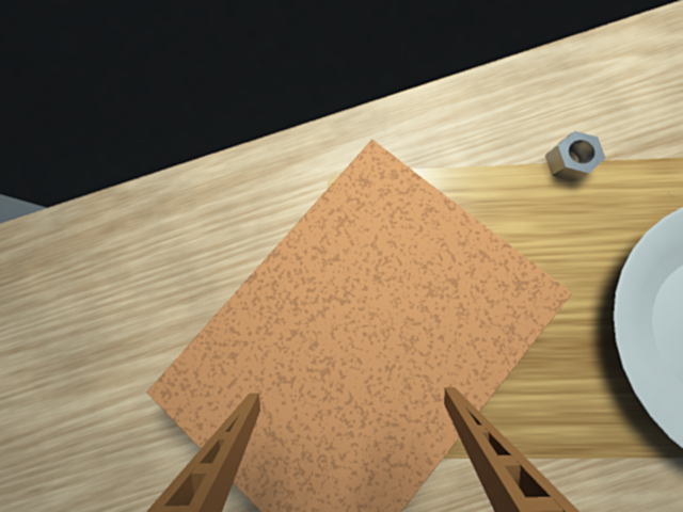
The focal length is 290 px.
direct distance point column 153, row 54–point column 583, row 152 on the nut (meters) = 0.523
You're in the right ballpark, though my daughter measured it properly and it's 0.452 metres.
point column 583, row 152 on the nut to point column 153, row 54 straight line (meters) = 0.452
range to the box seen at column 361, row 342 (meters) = 0.168
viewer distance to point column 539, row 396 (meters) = 0.194
